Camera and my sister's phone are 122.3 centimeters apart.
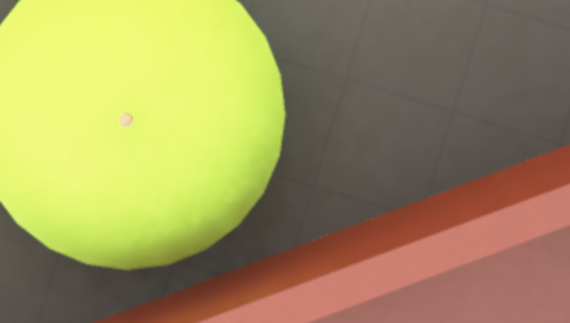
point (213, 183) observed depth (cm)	58.6
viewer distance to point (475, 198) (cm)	60.1
